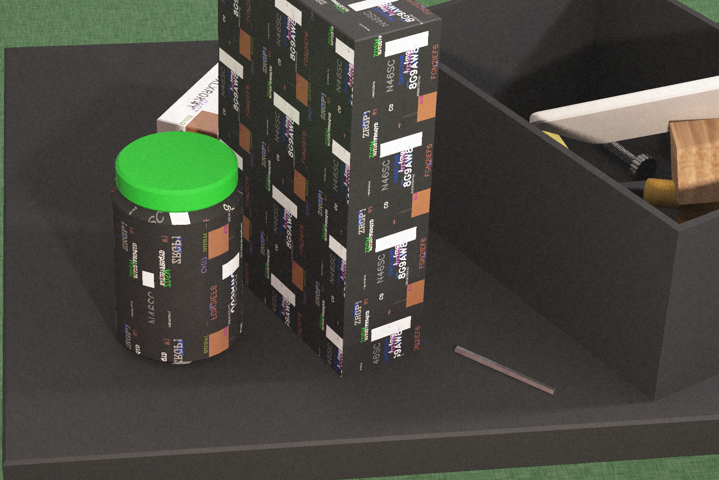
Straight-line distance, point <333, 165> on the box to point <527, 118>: 35 centimetres.
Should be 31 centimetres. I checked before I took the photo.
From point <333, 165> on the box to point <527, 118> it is 31 centimetres.
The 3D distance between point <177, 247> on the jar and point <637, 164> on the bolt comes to 34 centimetres.
